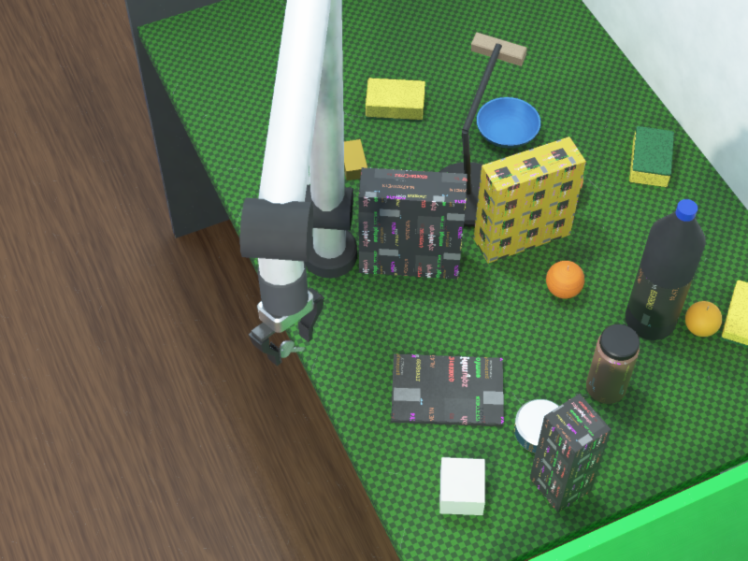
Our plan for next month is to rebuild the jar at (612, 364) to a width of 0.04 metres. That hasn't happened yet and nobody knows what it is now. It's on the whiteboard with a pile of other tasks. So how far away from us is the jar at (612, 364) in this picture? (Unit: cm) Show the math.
True size ~ 6.4 cm
Endpoints: (593, 357), (632, 370)
Apparent size = sqrt((632 - 593)**2 + (370 - 357)**2) = 41 px
Focal length ~ 1280 px
Depth = focal length * true size / apparent size = 1280 * 6.4 / 41 = 199.8 cm
